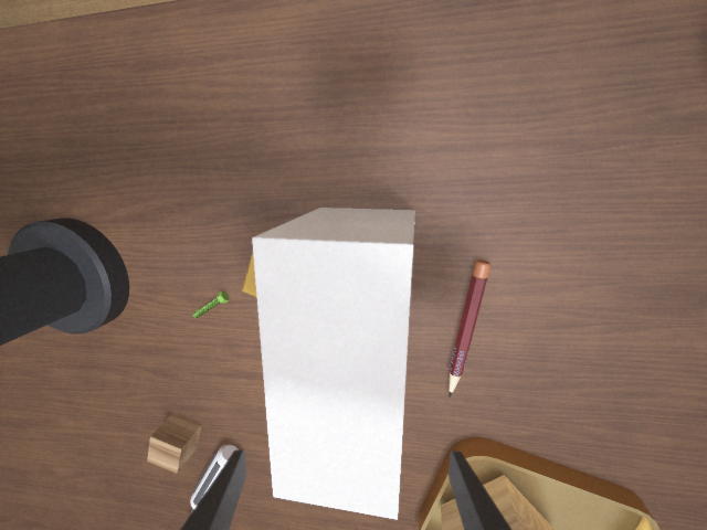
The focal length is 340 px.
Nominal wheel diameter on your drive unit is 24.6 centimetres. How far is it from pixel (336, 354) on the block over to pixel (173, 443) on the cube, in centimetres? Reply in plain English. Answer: Estimated: 21.9 centimetres.
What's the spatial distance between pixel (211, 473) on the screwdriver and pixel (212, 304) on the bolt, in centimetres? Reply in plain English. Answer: Roughly 14.7 centimetres.
